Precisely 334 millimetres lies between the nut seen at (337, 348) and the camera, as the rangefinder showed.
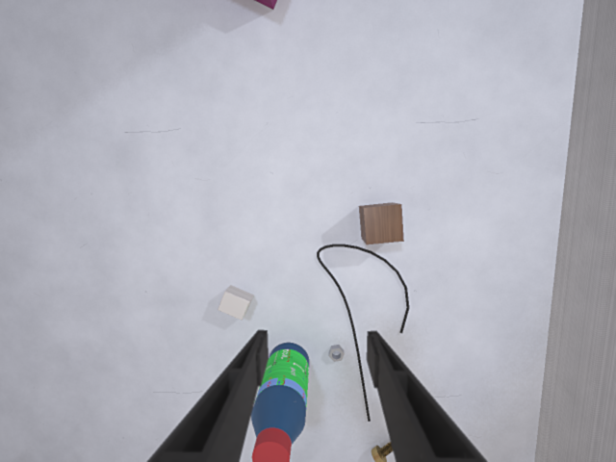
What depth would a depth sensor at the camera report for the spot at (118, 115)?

approx. 315 millimetres

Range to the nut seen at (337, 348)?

334 millimetres

